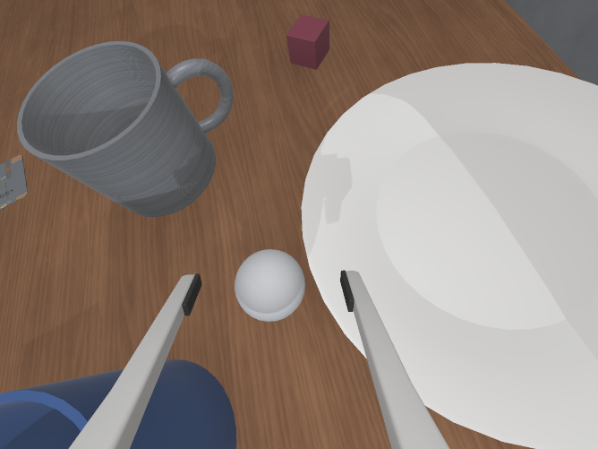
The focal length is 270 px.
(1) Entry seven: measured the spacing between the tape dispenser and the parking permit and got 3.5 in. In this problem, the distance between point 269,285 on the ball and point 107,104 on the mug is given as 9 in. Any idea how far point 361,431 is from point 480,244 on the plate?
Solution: 6.2 in
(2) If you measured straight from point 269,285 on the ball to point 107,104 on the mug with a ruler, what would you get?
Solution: 9 in
